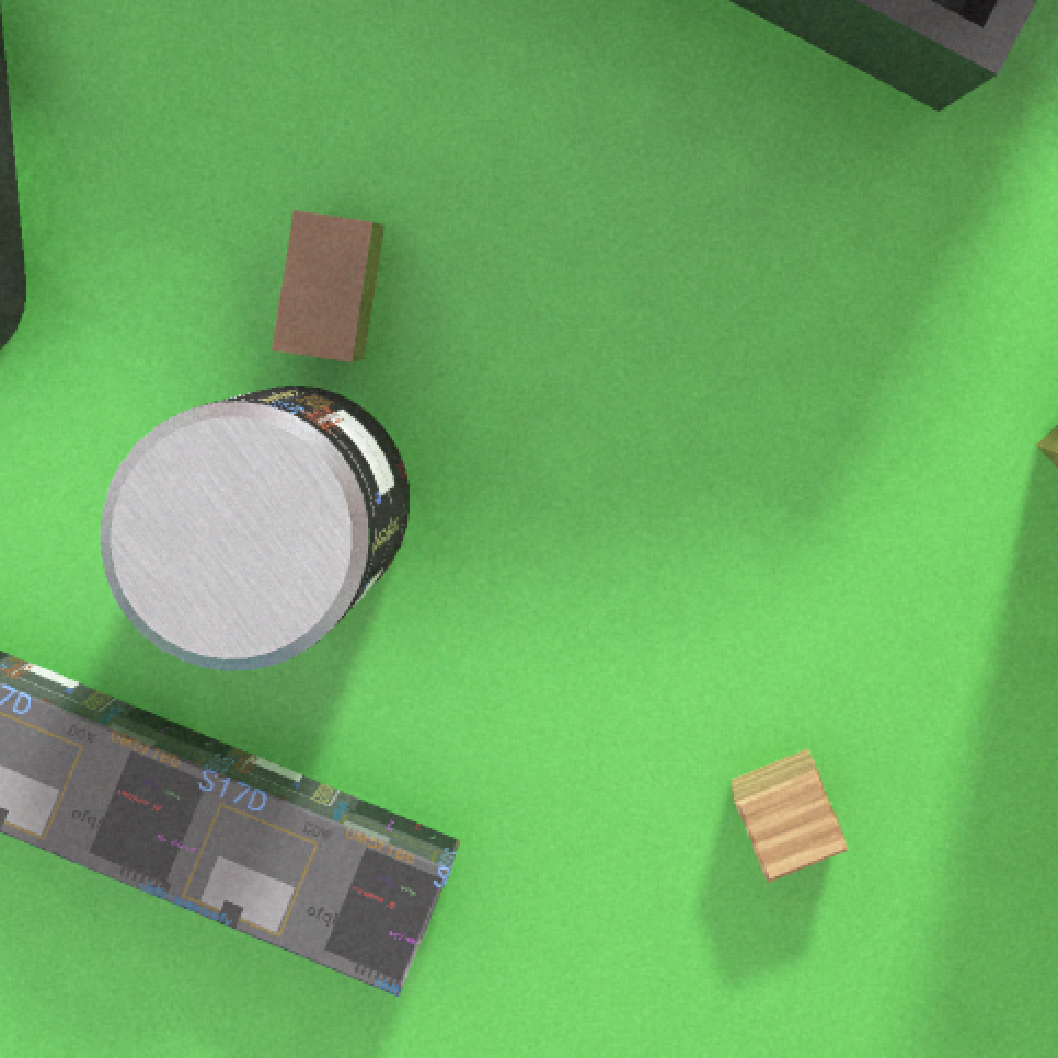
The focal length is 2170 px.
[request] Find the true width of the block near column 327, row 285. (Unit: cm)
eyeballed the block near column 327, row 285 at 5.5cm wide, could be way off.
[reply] That'd be about 2.8cm.
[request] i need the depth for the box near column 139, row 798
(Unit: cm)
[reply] Looks like 66.4cm.
